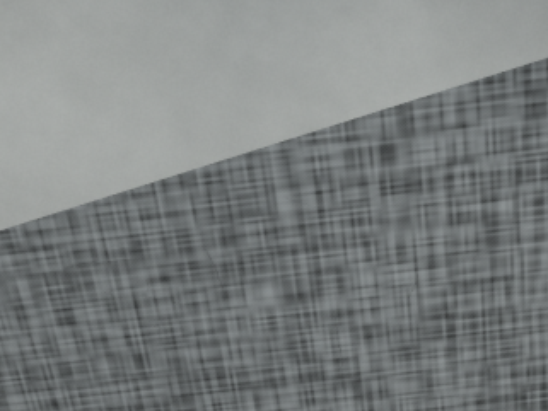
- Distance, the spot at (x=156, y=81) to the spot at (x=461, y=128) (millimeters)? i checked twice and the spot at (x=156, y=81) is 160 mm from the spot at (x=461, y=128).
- 160 mm.
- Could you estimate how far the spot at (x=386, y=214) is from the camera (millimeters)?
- 519 mm.
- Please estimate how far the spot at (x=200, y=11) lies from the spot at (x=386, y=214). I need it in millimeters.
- 150 mm.
